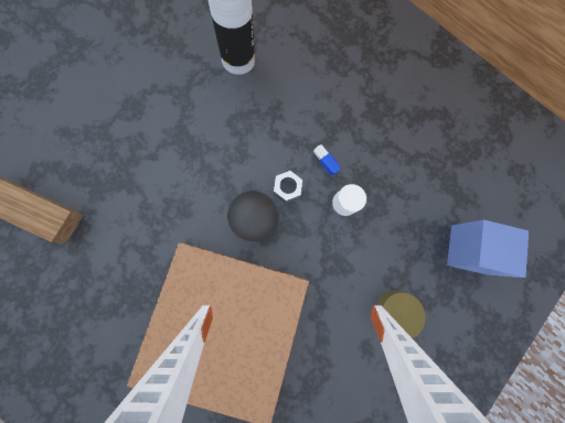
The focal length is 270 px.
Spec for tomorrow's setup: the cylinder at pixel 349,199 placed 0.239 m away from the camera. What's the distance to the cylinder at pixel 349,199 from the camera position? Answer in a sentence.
Measured from the camera, the cylinder at pixel 349,199 is 0.305 m away.

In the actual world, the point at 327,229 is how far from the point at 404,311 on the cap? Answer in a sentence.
The direct distance between the point at 404,311 on the cap and the point at 327,229 works out to 0.125 m.

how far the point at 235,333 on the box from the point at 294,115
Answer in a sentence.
The direct distance between the point at 235,333 on the box and the point at 294,115 works out to 0.274 m.

